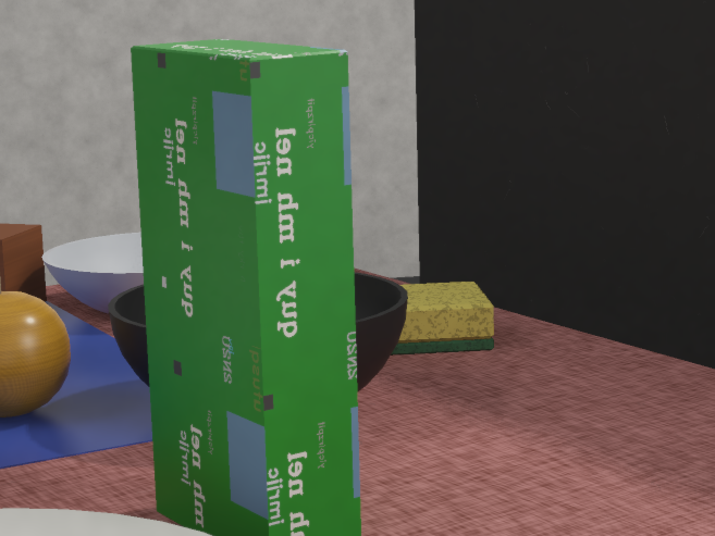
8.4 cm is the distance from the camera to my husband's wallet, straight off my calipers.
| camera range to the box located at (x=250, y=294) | 58.1 cm |
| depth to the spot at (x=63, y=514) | 61.3 cm |
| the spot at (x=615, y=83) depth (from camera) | 105.4 cm |
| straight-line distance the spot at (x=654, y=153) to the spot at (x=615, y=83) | 5.3 cm |
